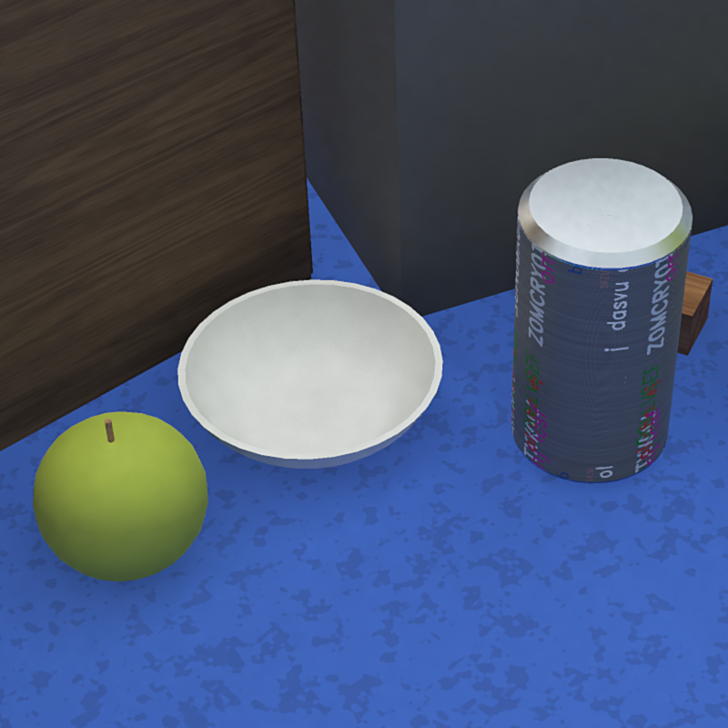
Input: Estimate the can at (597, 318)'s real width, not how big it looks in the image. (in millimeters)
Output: approx. 64 millimetres
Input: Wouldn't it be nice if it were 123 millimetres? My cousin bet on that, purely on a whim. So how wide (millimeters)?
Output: approx. 64 millimetres
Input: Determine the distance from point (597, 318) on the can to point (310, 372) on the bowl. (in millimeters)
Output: approx. 160 millimetres
